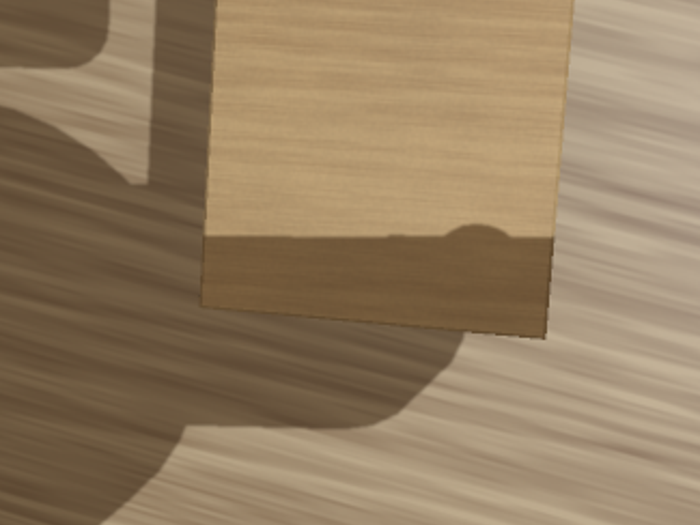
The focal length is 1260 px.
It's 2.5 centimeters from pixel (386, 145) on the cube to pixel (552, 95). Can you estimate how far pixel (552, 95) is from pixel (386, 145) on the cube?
2.5 centimeters.
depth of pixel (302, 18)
18.4 centimeters.
